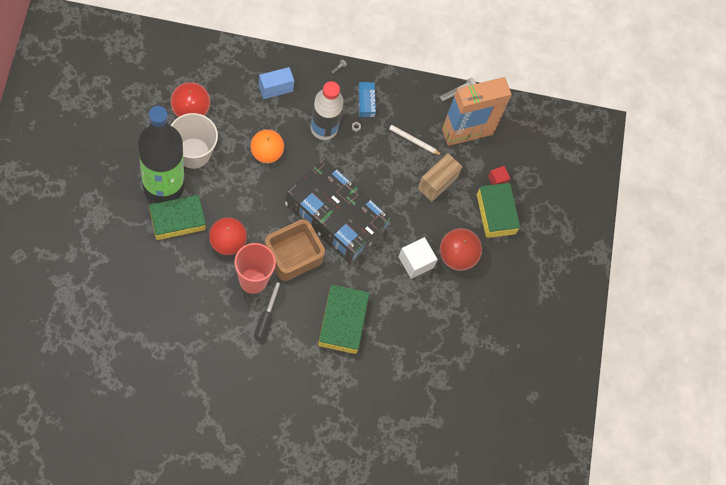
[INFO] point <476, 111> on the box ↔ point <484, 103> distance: 0.1 ft
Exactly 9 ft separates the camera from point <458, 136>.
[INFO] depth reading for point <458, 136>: 9 ft
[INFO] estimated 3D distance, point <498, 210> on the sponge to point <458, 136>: 0.6 ft
